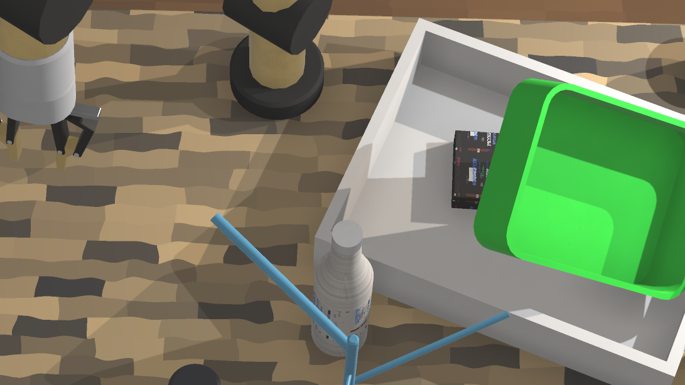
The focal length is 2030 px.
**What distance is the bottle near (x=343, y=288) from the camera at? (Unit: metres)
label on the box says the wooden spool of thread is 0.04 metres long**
~2.02 metres

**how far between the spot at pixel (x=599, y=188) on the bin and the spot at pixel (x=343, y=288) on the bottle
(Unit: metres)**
~0.32 metres

